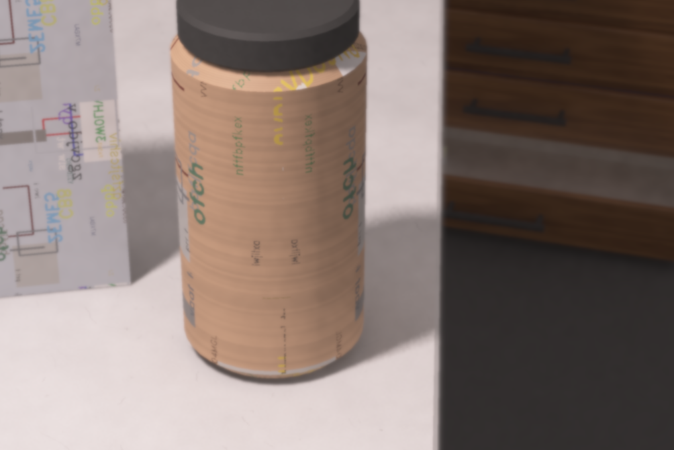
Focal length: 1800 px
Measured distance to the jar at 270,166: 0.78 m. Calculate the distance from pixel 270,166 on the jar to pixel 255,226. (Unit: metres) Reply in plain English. As the crow flies, pixel 270,166 on the jar to pixel 255,226 is 0.031 m.
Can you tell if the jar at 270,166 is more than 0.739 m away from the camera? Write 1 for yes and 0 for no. 1
